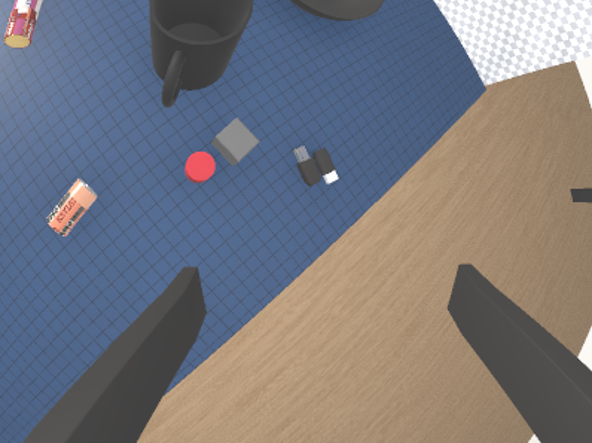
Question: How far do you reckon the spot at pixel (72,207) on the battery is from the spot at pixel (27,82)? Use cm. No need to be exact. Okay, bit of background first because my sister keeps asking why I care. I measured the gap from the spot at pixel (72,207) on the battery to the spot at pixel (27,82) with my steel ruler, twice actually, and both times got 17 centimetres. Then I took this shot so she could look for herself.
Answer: 17 centimetres

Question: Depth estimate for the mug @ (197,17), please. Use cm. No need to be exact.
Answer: 31 centimetres

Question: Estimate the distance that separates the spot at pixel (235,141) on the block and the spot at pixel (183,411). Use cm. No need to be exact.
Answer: 150 centimetres

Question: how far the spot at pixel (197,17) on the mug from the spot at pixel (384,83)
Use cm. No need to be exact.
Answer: 27 centimetres

